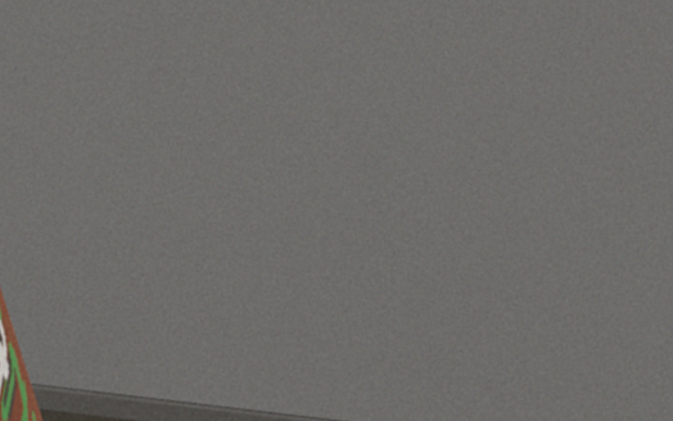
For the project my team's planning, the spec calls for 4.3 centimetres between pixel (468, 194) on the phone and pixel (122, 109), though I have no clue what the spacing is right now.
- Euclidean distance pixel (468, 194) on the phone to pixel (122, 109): 4.7 centimetres.
